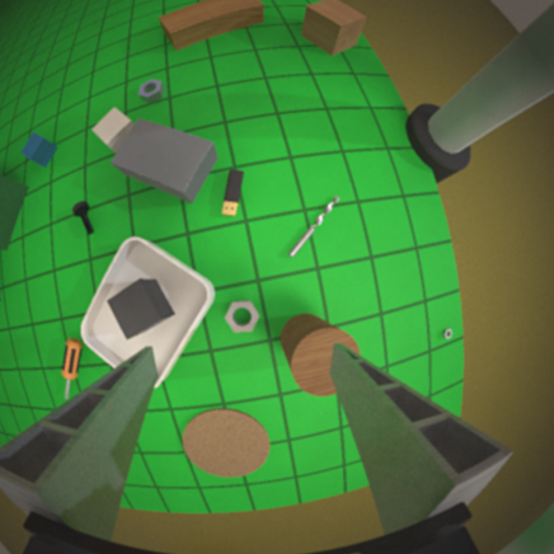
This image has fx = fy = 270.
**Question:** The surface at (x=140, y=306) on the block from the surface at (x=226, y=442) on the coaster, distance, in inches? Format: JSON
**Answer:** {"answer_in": 6.3}

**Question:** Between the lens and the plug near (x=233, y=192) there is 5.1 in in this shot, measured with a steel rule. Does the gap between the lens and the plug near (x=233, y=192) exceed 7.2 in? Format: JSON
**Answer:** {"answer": false}

